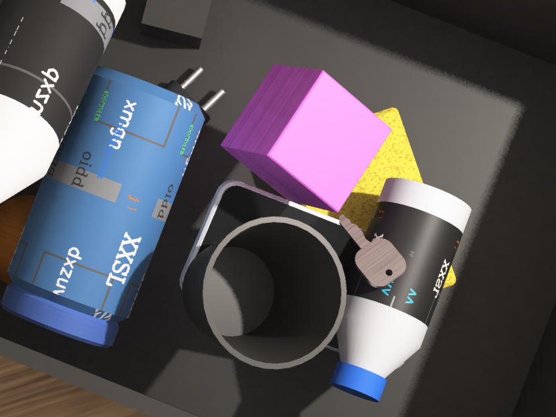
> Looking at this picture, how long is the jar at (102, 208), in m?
0.145 metres
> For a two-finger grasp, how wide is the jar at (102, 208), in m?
0.072 metres
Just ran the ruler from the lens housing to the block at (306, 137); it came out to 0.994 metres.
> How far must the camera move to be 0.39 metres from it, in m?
0.604 metres
